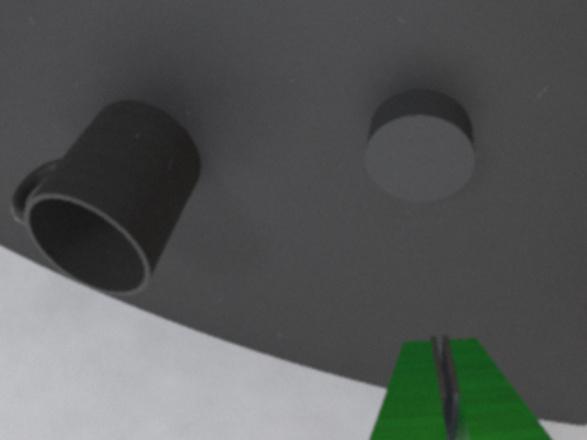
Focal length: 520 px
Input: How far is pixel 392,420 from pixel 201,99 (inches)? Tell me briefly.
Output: Roughly 10 inches.
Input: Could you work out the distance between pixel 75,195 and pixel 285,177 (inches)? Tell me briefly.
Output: roughly 5.1 inches
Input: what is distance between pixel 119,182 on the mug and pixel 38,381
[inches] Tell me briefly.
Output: Looks like 10.1 inches.
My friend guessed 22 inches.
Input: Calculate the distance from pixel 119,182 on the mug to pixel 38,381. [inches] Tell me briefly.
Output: Estimated: 10.1 inches.
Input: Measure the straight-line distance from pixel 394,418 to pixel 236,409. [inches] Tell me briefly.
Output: ~16.3 inches
